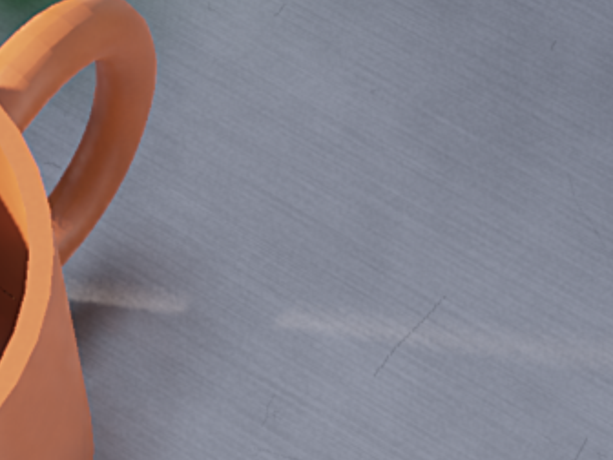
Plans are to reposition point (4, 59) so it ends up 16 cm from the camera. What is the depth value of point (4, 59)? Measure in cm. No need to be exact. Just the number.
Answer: 23
